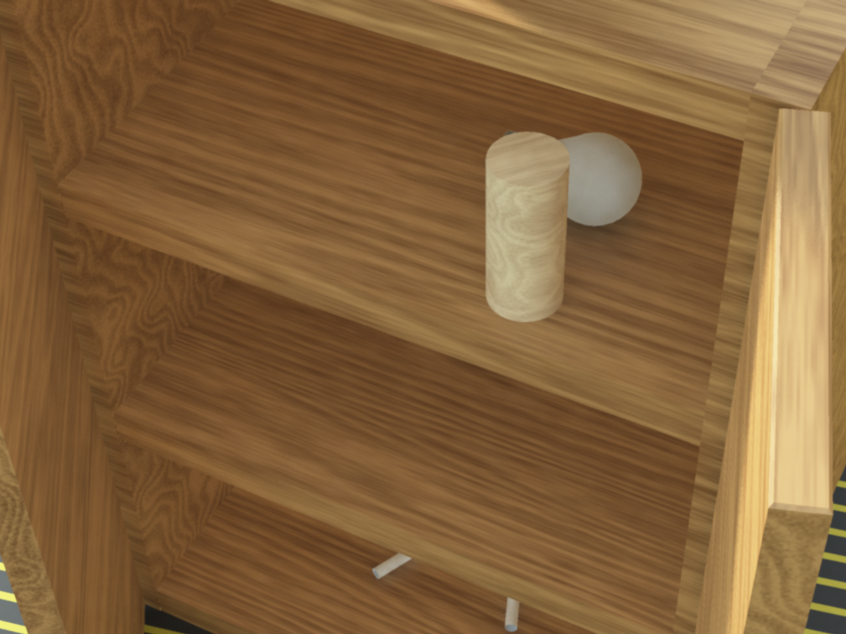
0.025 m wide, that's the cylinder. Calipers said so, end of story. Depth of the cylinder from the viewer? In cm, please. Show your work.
True span = 2.5 cm (given)
Opposite edges: (486, 226), (566, 227)
Span in pixels = √((566 - 486)² + (227 - 226)²) = 80 px
Focal length ≈ 1680 px
Depth = focal length · true span / span in pixels = 1680 · 2.5 / 80 = 52.5 cm
